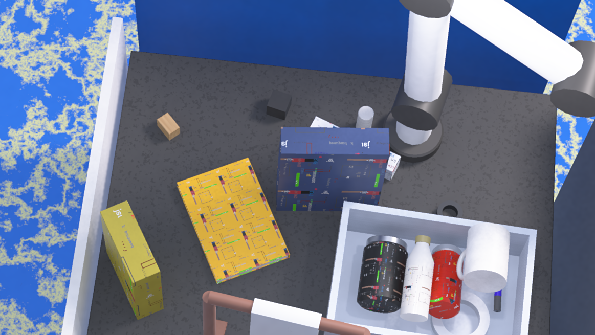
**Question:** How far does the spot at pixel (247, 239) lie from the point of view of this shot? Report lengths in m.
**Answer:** approximately 3.25 metres

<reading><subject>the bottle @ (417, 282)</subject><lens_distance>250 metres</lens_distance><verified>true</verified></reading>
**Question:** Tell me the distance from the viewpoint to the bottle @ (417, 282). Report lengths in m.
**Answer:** It looks closer to 3.11 metres, so I'd double-check that 250 metres.

